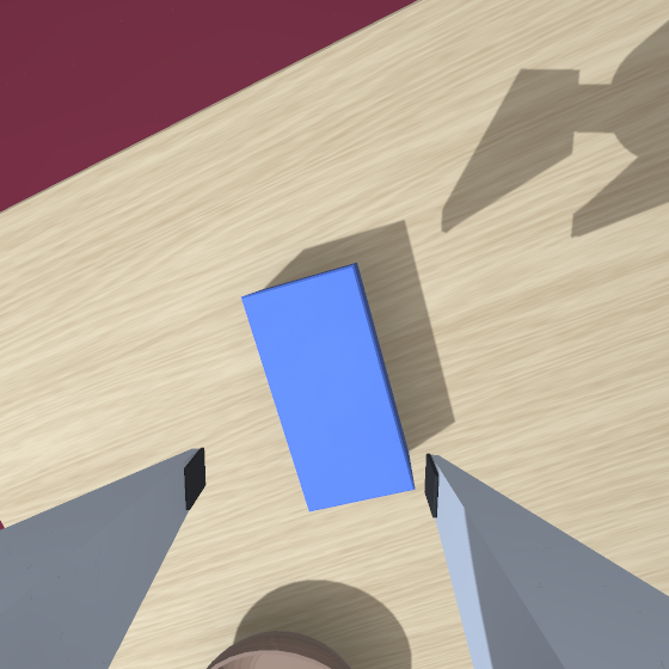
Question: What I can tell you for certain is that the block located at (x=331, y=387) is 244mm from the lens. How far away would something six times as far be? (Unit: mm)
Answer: 1464mm

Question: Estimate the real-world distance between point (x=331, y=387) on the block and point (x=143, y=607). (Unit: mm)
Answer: 251mm

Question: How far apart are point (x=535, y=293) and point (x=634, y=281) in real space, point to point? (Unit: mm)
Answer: 57mm

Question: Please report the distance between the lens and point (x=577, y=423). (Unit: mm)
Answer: 285mm

